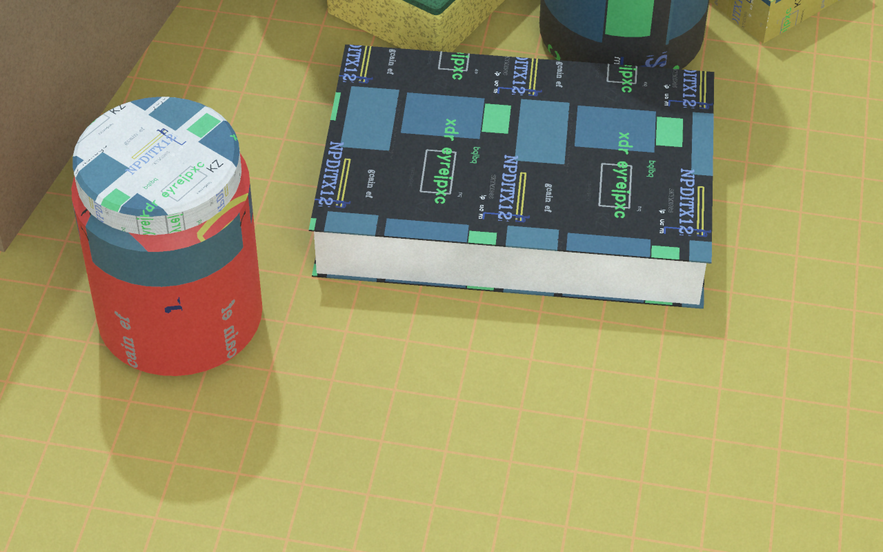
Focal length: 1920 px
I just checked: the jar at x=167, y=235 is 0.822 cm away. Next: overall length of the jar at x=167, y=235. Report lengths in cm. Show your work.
0.822 cm can't be right, so I'll go by the picture.
Distance from the camera ≈ 82.2 cm
Edge pixels: (151, 97), (179, 374)
Apparent size = √((179 - 151)² + (374 - 97)²) = 278 px
True size = distance from the camera × apparent size / focal length = 82.2 × 278 / 1920 = 11.9 cm
